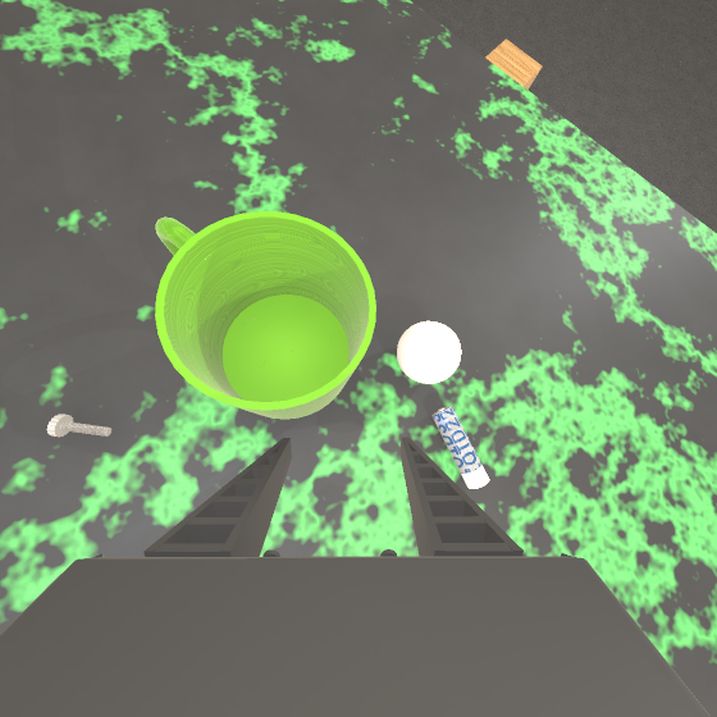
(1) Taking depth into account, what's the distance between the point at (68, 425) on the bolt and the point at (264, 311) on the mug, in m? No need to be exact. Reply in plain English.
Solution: Straight-line distance, the point at (68, 425) on the bolt to the point at (264, 311) on the mug: 0.12m.
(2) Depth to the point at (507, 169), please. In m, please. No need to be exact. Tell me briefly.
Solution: The camera is separated from the point at (507, 169) by 0.26m.
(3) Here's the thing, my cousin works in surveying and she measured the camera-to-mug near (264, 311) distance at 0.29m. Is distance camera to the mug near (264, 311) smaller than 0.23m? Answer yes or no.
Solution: no
